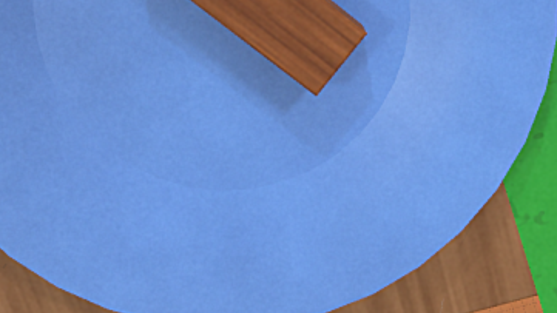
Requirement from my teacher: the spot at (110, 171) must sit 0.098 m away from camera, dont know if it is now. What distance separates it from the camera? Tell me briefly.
0.359 m.
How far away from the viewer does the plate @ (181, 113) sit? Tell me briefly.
Roughly 0.354 m.
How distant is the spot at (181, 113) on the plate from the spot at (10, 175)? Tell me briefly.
Estimated: 0.067 m.
